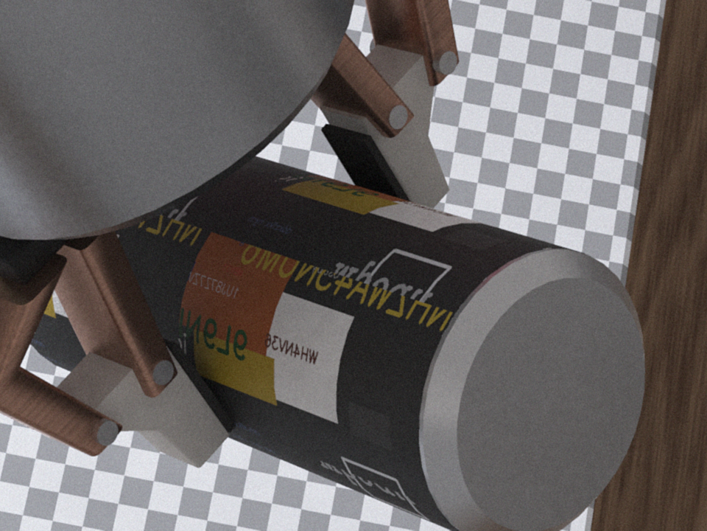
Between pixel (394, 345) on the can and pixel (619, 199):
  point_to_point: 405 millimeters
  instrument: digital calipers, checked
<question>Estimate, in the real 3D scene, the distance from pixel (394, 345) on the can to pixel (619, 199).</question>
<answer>From what you told me, 405 millimeters.</answer>
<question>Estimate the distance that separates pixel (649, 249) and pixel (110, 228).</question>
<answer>It comes to 1177 millimeters.</answer>
